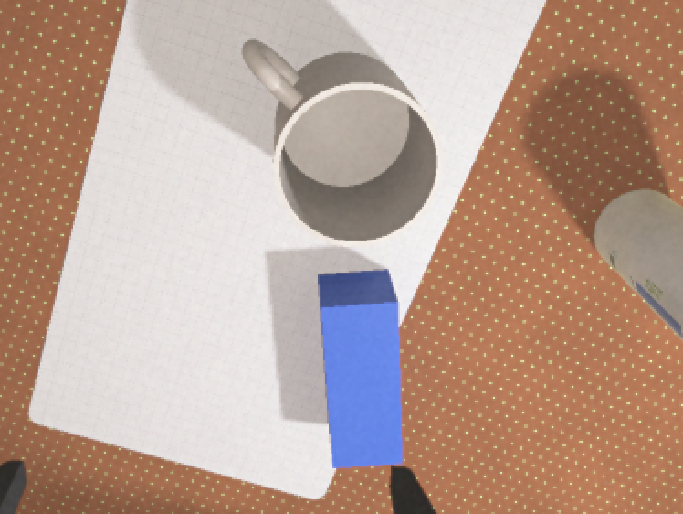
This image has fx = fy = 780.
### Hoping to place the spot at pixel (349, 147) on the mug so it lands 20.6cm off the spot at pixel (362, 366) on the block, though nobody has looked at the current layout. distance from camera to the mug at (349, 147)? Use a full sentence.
Relative to the camera, the mug at (349, 147) sits at a depth of 47.7cm.

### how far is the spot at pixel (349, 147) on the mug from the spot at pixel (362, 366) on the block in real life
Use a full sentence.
Between the spot at pixel (362, 366) on the block and the spot at pixel (349, 147) on the mug, the distance is 13.5cm.

